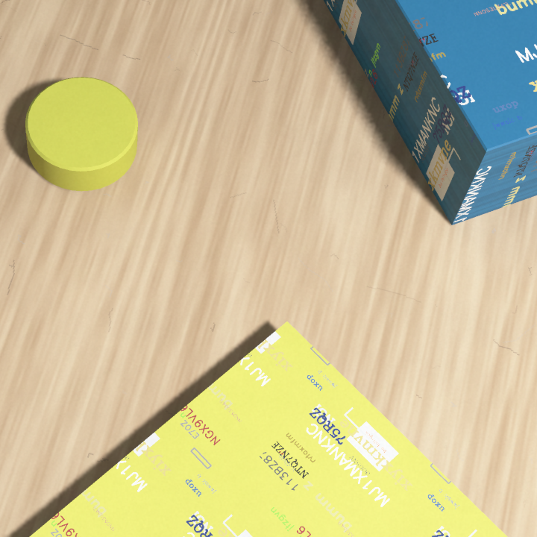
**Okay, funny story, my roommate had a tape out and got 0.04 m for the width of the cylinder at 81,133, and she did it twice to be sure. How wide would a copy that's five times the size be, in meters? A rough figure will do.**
0.2 m.

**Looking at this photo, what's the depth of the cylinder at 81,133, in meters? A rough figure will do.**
Around 0.48 m.

